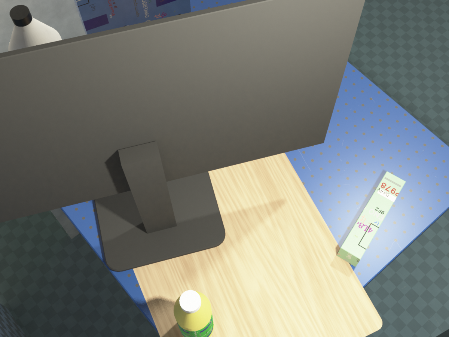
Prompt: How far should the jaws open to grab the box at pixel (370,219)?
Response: 38 mm

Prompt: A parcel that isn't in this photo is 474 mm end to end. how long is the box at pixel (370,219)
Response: 181 mm

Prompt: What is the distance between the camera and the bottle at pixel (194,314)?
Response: 822 mm

